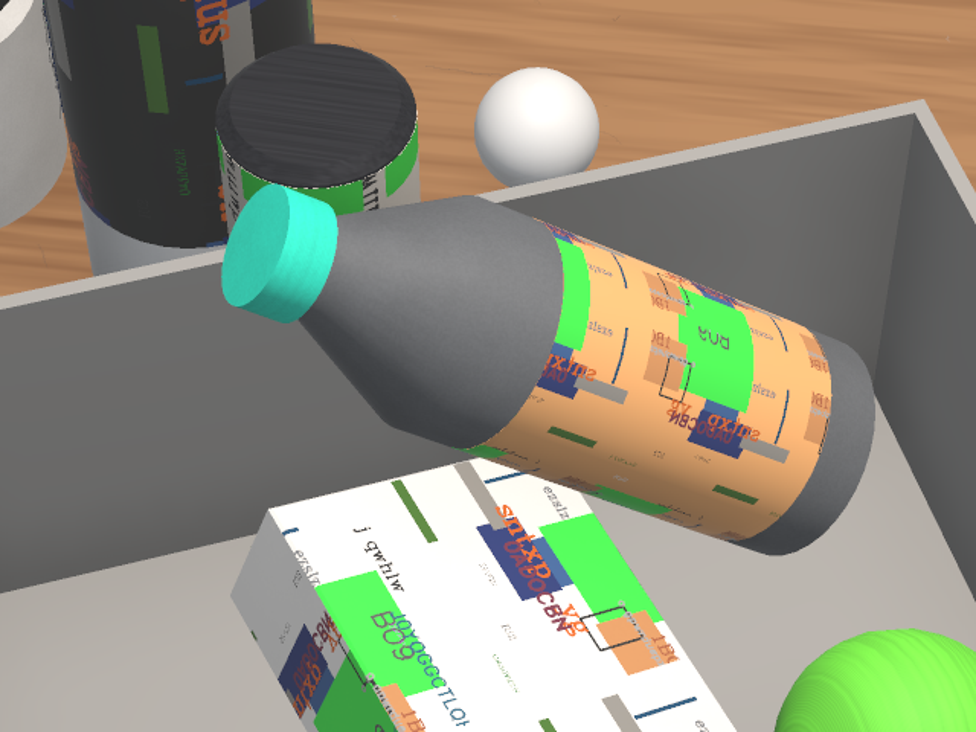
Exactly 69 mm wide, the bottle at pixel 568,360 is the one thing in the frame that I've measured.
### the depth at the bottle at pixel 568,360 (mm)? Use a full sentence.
The z-distance from the camera to the bottle at pixel 568,360 is 775 mm.

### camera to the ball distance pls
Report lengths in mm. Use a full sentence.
The ball is at a depth of 1021 mm.

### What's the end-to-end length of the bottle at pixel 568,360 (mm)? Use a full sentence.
The longest visible dimension of the bottle at pixel 568,360 is 204 mm.

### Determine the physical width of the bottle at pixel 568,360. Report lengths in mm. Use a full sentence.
Width-wise, the bottle at pixel 568,360 comes in at 69 mm.

